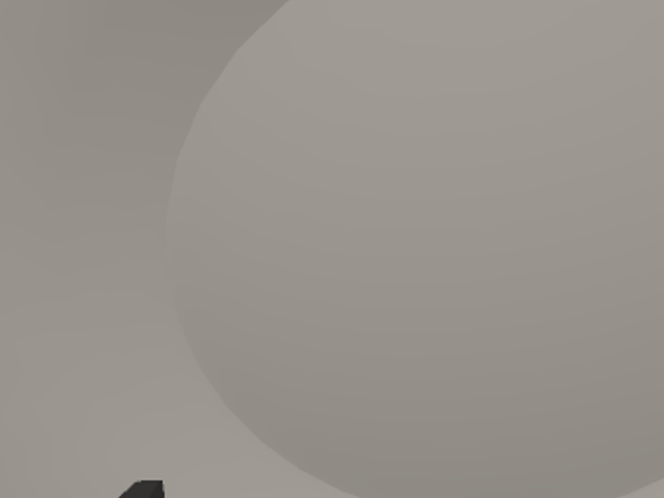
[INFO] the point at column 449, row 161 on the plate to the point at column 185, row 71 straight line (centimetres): 4.9
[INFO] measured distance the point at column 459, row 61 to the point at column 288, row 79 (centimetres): 3
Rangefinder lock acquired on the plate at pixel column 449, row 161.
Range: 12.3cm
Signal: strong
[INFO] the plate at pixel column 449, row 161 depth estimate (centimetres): 12.3
